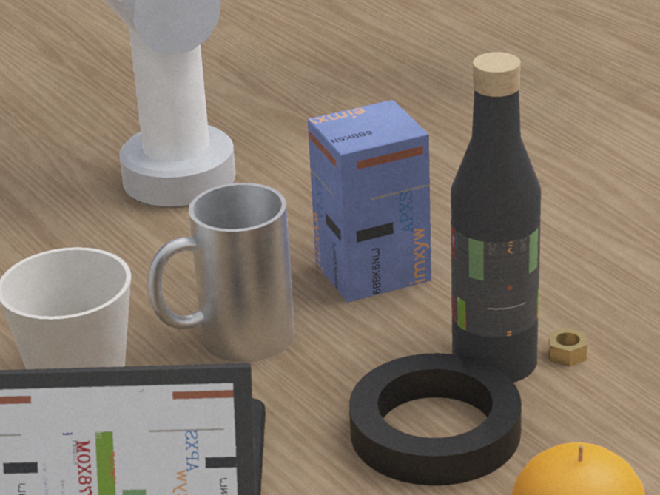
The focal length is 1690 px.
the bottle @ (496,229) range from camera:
110.3cm
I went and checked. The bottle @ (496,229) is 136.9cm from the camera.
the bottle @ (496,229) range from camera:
136.9cm
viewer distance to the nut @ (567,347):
146.3cm
